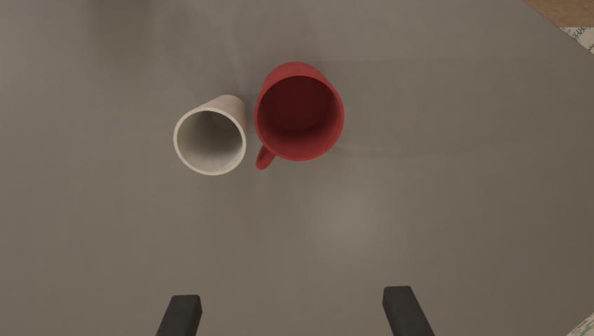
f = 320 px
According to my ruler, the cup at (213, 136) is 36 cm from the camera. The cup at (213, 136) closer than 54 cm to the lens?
Yes
